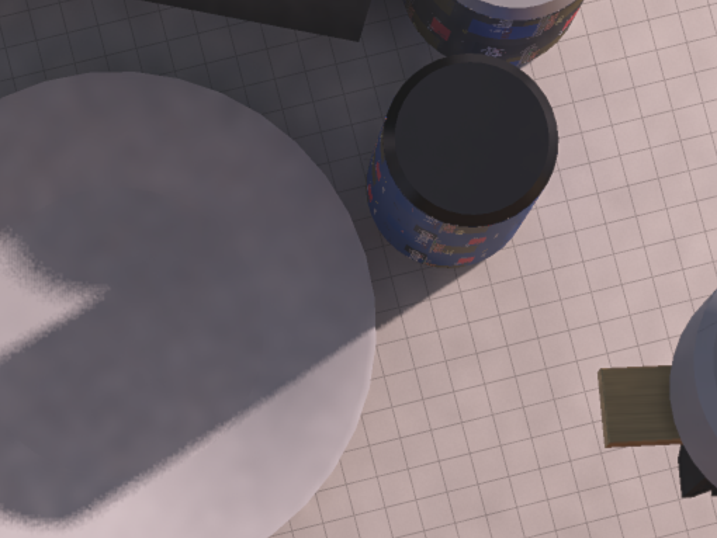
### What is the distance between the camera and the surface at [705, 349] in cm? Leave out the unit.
119.1

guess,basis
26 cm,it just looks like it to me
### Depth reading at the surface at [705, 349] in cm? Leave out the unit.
119.1

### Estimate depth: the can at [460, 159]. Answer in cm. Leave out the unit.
157.2

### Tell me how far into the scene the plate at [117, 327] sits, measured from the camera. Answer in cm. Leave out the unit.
167.4

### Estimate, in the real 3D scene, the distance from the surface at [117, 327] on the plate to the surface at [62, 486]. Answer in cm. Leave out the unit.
6.7

